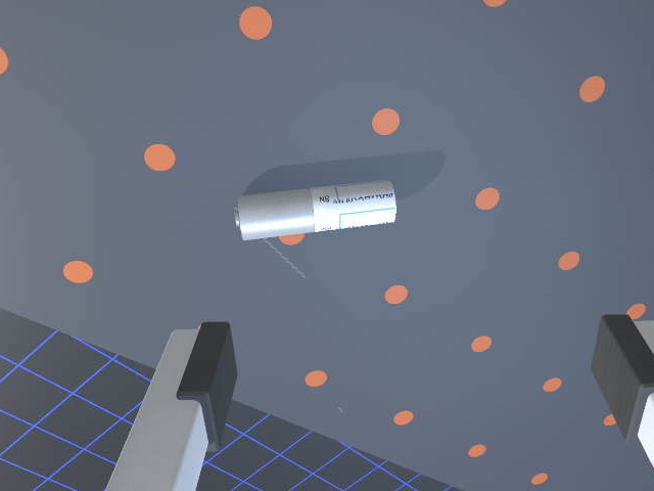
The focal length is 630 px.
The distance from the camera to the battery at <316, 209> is 19.8cm.
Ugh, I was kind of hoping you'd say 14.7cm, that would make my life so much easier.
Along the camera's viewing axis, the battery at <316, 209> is 19.8cm out.
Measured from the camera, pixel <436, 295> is 24.4cm away.
